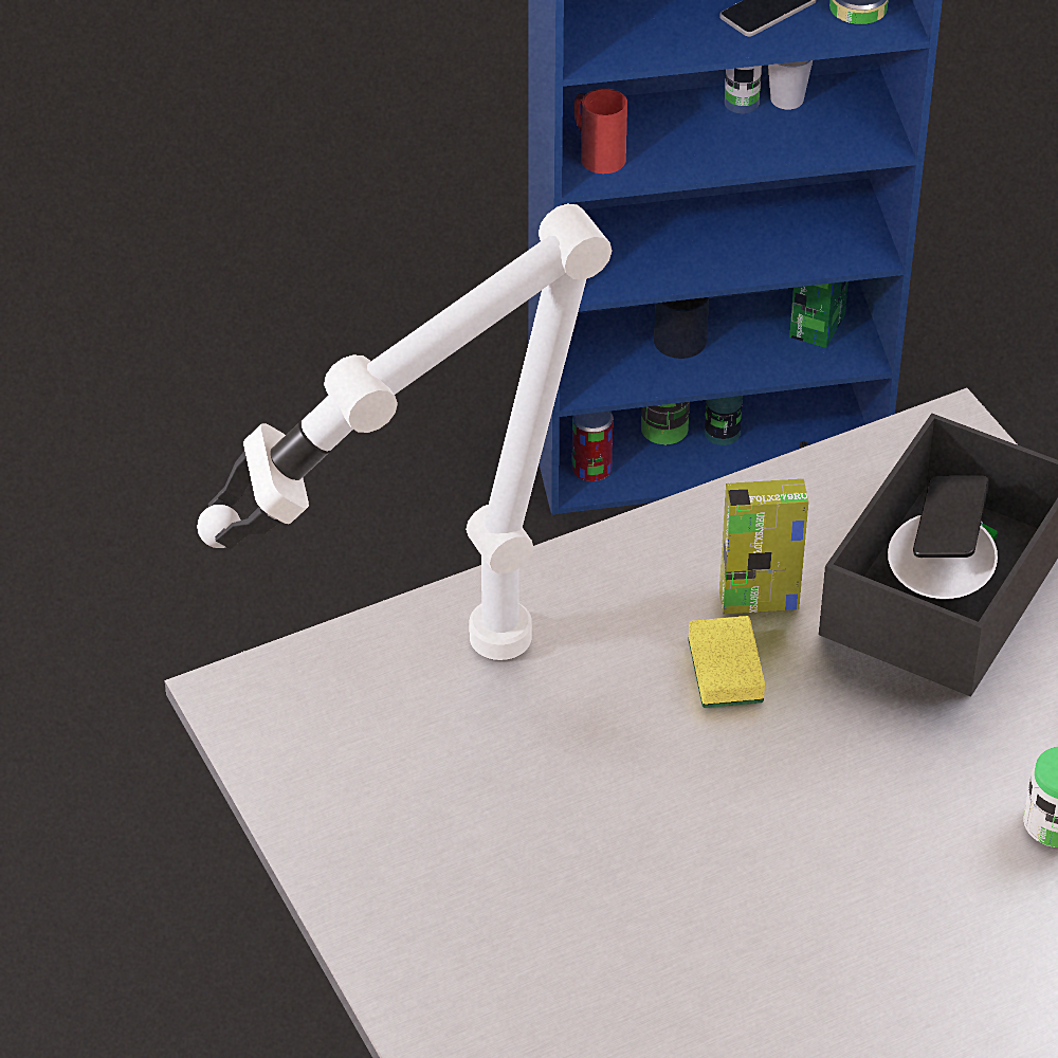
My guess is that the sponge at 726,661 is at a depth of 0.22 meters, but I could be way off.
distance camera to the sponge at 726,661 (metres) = 3.75
